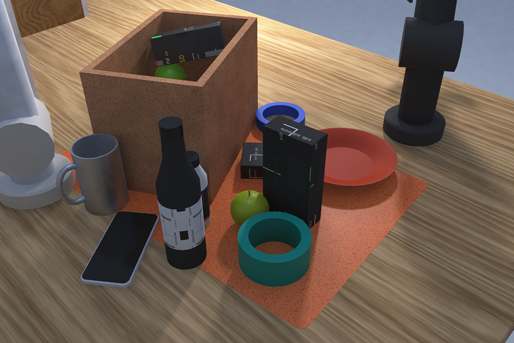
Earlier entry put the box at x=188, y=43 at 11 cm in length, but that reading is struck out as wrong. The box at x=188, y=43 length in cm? I'd say 12.9 cm.
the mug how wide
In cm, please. Something like 10.3 cm.
